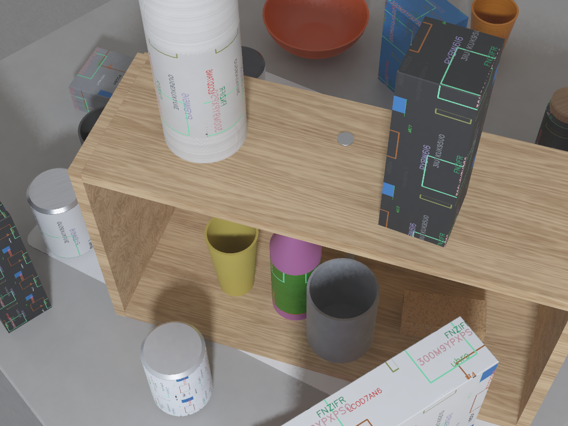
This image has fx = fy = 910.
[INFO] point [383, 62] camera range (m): 1.375
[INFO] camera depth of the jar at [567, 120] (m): 1.189
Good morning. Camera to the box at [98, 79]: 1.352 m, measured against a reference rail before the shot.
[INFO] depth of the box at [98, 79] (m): 1.352
